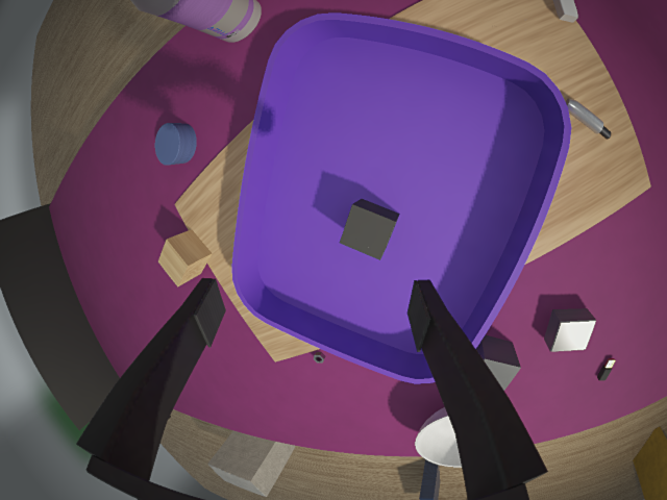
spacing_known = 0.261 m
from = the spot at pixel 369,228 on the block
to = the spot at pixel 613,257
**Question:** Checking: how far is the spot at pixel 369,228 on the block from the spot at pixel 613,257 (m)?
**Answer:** 0.261

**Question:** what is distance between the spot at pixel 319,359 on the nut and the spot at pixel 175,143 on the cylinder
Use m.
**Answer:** 0.315

